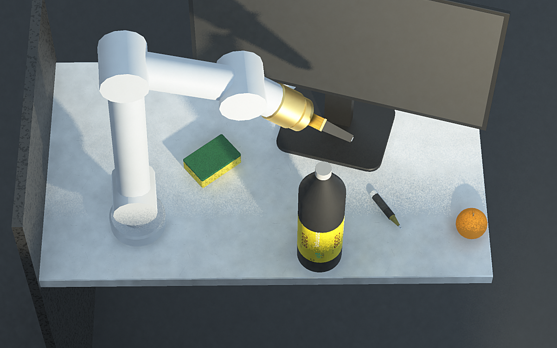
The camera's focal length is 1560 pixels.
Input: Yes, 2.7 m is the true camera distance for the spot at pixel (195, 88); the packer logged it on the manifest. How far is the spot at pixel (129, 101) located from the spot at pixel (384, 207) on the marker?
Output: around 0.67 m
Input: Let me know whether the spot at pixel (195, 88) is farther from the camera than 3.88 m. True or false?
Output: false
